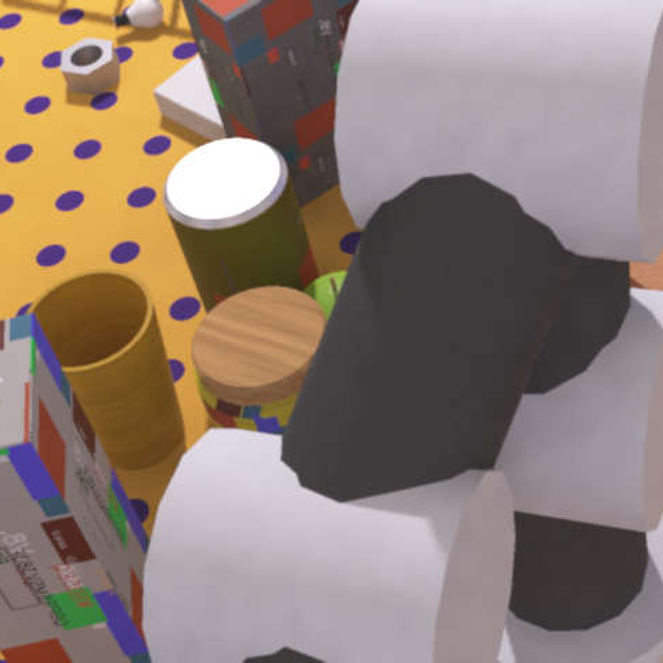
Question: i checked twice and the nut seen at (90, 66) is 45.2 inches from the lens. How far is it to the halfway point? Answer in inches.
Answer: 22.6

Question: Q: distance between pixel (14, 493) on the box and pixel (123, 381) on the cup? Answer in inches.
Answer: 6.8

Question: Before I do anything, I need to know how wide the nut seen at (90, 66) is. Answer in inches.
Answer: 1.6

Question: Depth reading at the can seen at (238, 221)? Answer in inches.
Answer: 34.8

